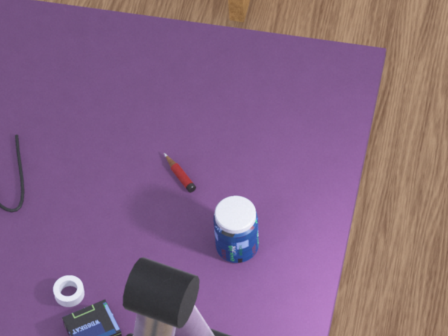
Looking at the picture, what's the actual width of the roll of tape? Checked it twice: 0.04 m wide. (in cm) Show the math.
Actual size = 4.0 cm (given)
No estimate is needed, so the answer is 4.0 cm.
